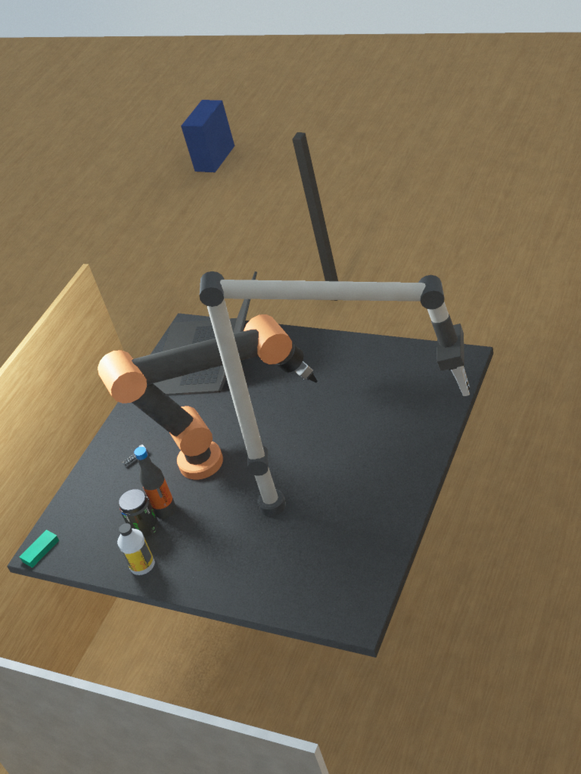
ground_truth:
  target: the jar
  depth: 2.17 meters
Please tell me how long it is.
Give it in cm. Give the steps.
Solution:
Distance from the camera = 217.0 cm (from the question)
Edge pixels: (127, 491), (149, 535)
Apparent size = √((149 − 127)² + (535 − 491)²) = 49 px
Focal length ≈ 1110 px
True size = distance from the camera × apparent size ÷ focal length = 217.0 × 49 ÷ 1110 = 9.6 cm
